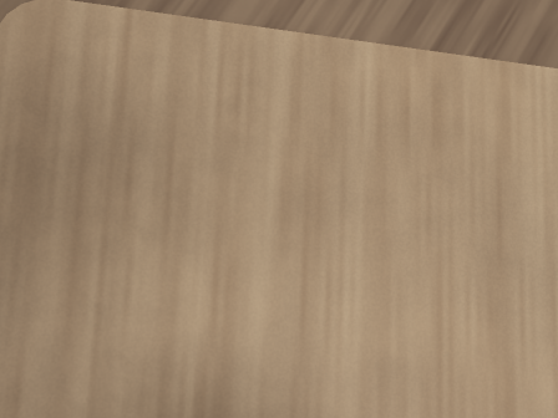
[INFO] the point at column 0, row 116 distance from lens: 7.6 inches
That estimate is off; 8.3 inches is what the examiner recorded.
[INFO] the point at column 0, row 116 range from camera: 8.3 inches
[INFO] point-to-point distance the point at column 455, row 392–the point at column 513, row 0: 5.3 inches
